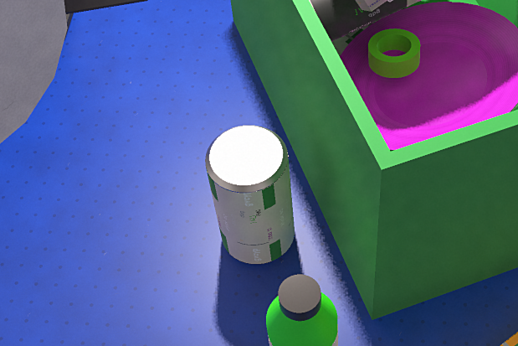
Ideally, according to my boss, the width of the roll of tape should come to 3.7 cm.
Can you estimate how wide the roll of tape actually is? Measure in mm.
roughly 47 millimetres
